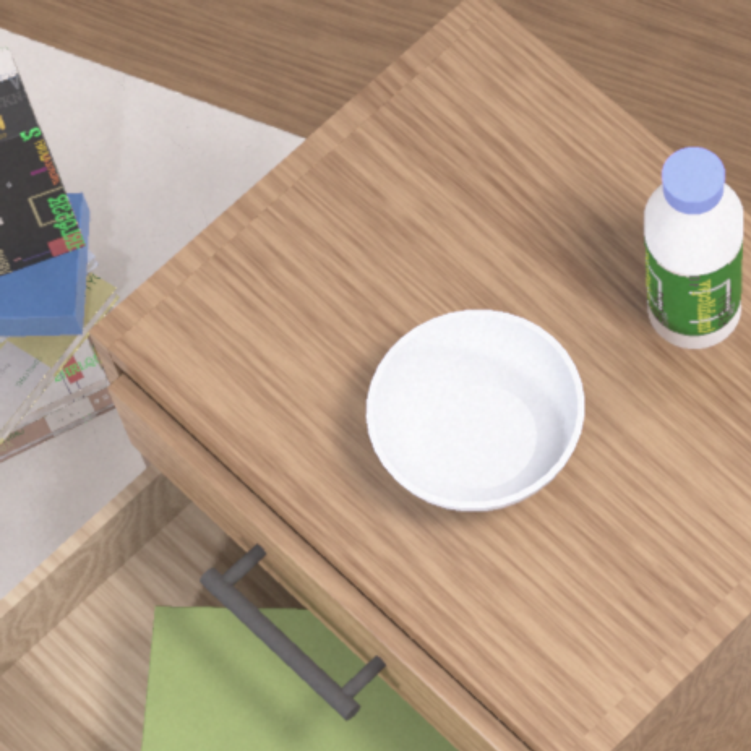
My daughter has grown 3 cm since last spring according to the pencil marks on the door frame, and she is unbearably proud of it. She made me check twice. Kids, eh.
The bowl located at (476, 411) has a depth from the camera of 158 cm.
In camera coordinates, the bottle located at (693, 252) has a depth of 150 cm.
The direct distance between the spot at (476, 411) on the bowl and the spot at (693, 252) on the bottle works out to 16 cm.
